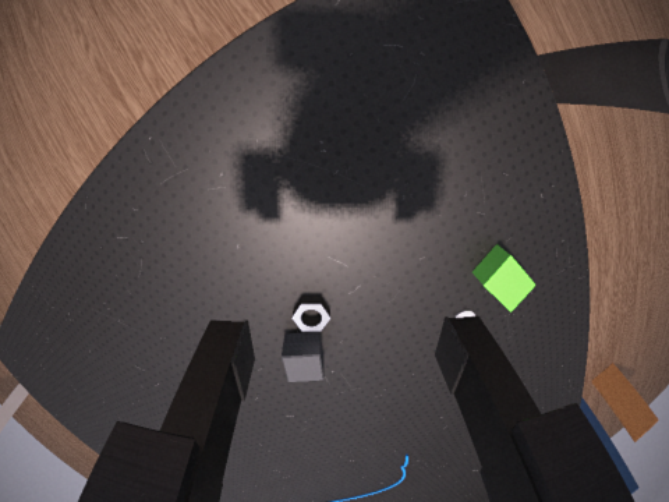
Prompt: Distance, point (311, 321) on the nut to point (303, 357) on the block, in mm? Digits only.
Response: 31

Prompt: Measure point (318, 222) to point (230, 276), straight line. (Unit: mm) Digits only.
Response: 82

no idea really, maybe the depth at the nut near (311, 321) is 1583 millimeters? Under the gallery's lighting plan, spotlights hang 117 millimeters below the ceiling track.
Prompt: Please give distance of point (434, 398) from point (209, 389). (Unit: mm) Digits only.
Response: 295

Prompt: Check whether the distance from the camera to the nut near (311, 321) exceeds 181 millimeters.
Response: Yep

